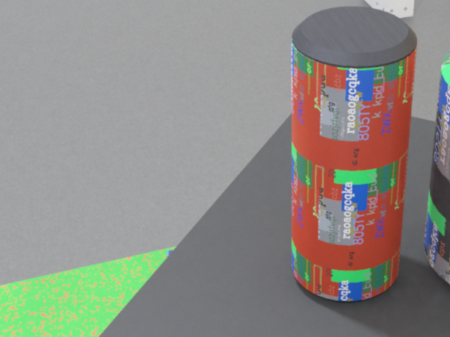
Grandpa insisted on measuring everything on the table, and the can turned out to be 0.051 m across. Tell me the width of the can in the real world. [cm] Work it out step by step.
True span = 5.1 cm (your figure)
There's nothing to calculate: the width is 5.1 cm.
